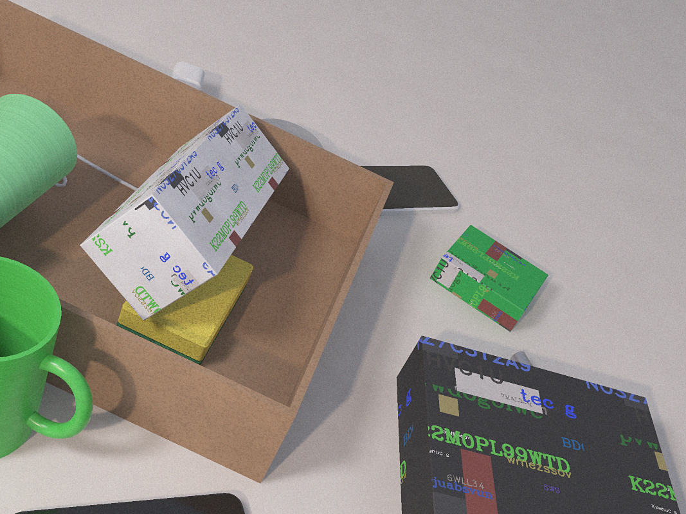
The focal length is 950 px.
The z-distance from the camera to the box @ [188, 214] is 64.5 cm.
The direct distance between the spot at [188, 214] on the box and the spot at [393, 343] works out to 23.7 cm.
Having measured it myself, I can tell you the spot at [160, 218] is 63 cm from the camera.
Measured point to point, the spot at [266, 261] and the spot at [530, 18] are 80.5 cm apart.
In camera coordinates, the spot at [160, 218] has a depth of 63 cm.
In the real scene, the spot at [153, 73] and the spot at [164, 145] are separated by 7.2 cm, point to point.
